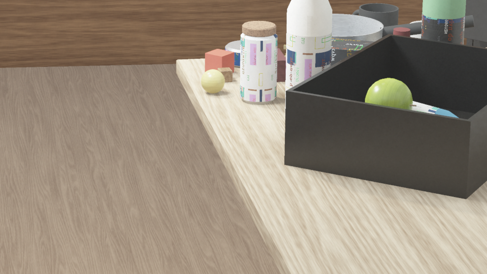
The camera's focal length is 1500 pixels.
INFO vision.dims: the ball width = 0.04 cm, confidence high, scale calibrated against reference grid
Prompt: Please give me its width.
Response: I think there's been a mix-up: it looks like 0.04 m, not 0.04 cm.

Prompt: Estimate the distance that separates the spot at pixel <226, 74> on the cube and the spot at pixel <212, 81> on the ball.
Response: I get 0.09 m.

